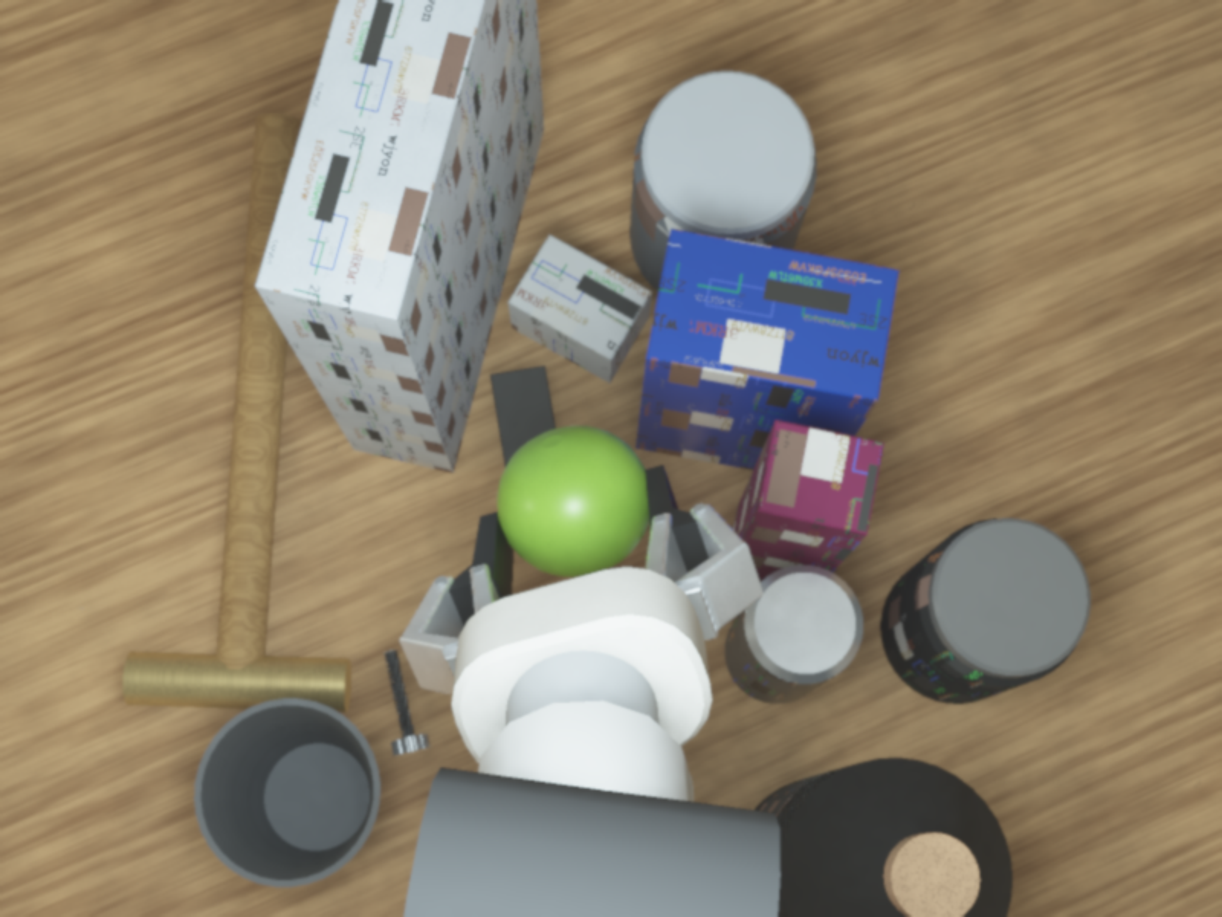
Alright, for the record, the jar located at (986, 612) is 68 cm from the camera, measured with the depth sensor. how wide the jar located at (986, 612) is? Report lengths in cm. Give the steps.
Distance from the camera ≈ 68.0 cm (from the question)
Endpoints: (955, 530), (1012, 689)
Apparent size = √((1012 − 955)² + (689 − 530)²) = 169 px
Focal length ≈ 1850 px
True size = distance from the camera × apparent size ÷ focal length = 68.0 × 169 ÷ 1850 = 6.2 cm
